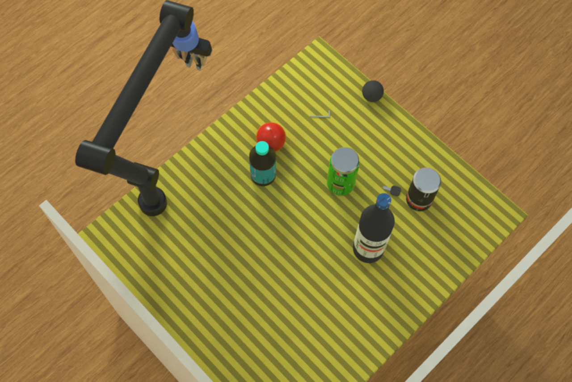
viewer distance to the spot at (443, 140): 9.2 ft
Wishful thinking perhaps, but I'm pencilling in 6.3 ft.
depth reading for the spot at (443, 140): 9.2 ft
